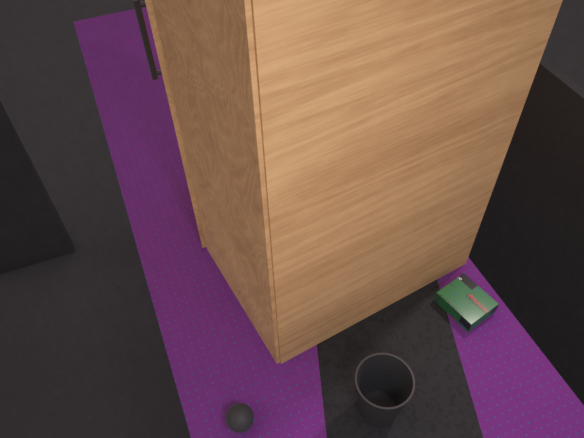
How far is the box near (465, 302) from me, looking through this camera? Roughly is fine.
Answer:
96 centimeters or so.
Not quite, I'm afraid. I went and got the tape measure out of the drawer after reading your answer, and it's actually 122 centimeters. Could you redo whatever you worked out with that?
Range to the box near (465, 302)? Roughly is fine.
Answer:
That's 122 centimeters.
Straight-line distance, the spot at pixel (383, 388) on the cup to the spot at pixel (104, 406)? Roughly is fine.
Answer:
It comes to 138 centimeters.
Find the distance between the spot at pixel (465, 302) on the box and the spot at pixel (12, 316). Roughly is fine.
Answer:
I get 196 centimeters.
